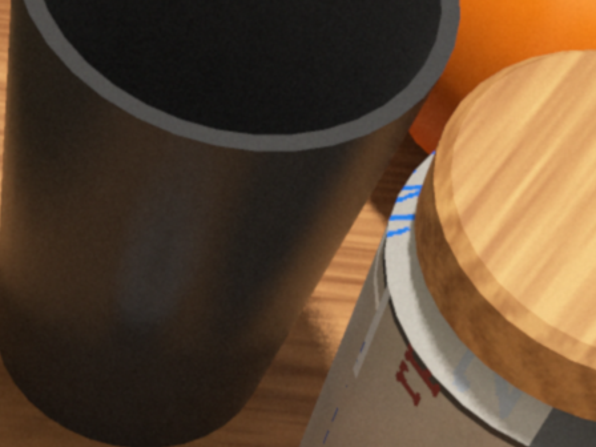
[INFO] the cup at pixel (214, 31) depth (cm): 53.6
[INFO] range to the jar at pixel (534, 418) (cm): 43.1
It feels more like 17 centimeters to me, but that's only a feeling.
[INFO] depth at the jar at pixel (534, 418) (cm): 43.1
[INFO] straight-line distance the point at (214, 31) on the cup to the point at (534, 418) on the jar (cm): 12.9
